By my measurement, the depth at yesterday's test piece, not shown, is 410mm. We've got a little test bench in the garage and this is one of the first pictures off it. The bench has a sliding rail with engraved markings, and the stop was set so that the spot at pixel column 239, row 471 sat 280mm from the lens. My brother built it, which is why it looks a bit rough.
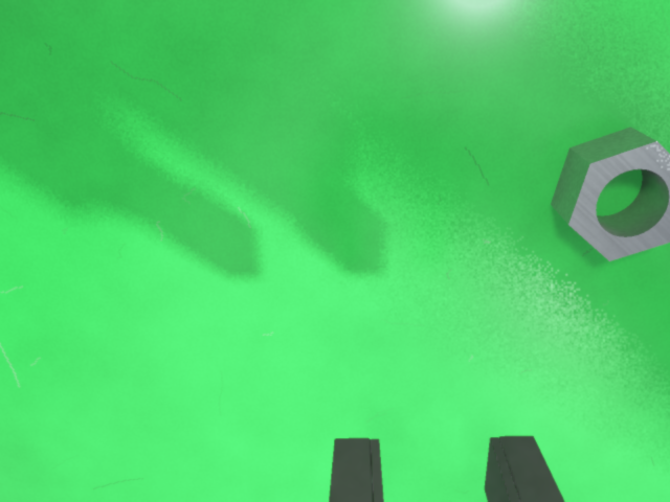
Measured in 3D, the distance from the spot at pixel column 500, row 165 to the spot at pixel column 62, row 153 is 157mm.
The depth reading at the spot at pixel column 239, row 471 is 280mm.
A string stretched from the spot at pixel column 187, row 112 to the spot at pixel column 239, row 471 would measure 165mm.
